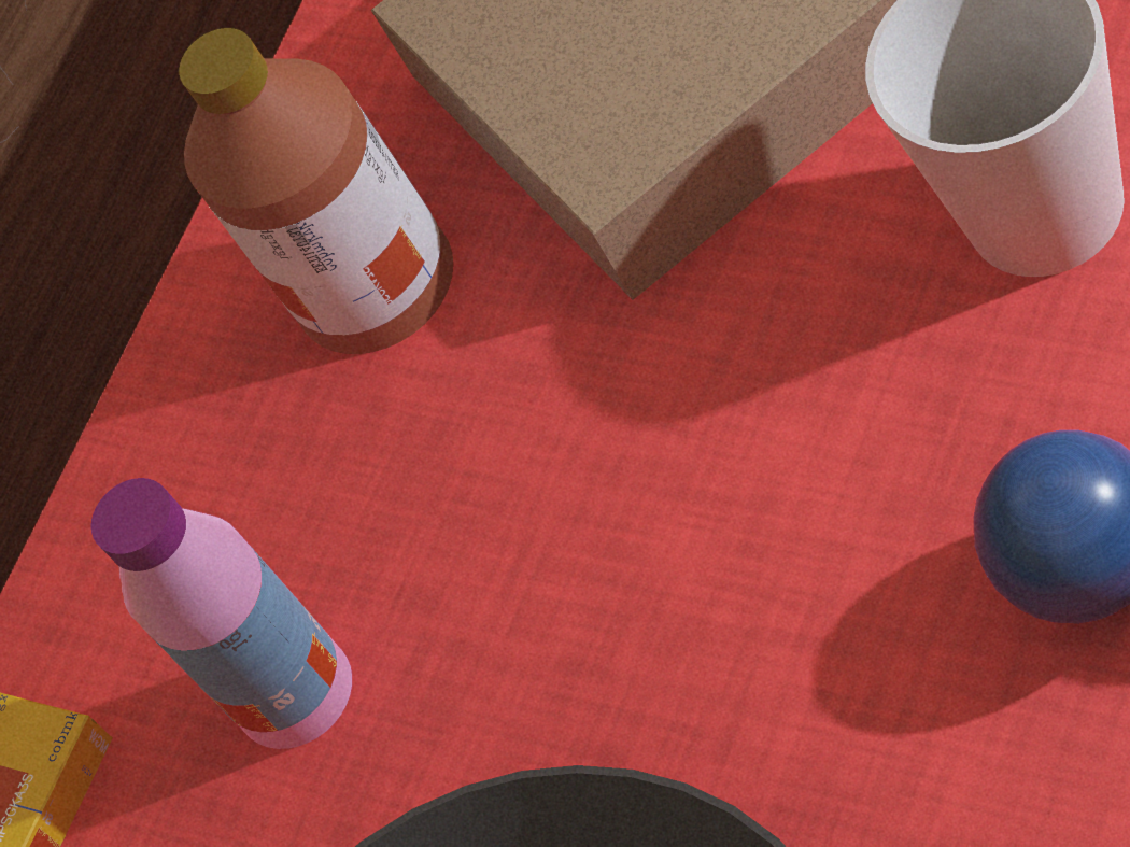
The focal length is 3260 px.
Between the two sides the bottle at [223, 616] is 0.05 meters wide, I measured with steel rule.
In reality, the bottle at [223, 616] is 0.05 meters wide.
